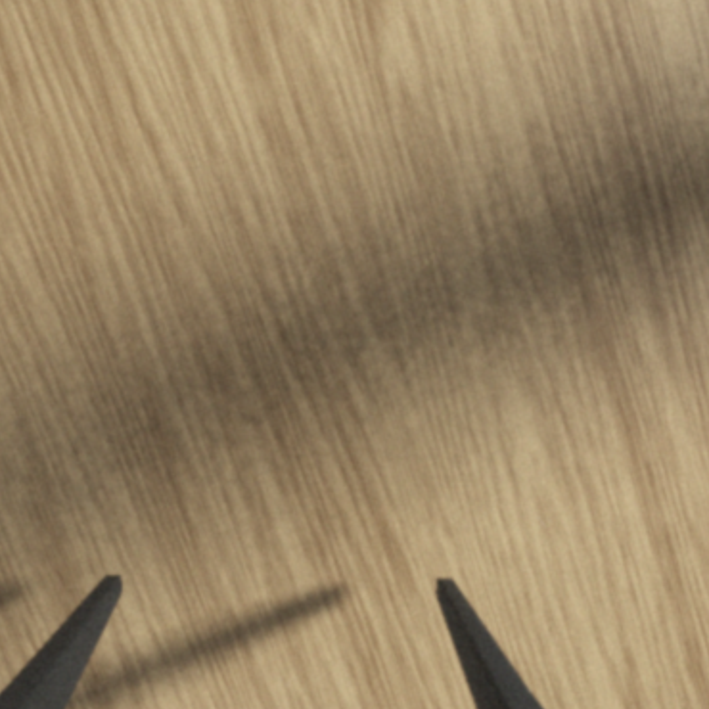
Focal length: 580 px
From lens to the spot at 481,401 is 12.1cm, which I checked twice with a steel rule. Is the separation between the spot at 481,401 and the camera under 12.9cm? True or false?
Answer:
true
